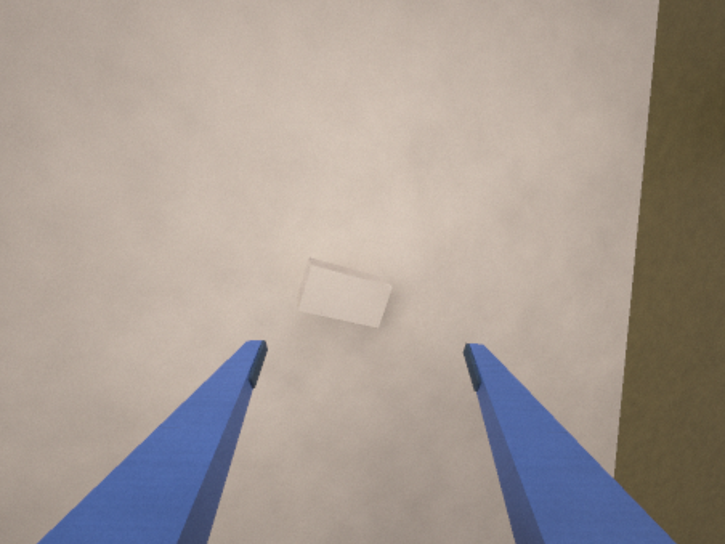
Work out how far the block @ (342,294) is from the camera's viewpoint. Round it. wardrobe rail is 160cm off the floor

18cm.

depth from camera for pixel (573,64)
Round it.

21cm.

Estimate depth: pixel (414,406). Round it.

24cm.

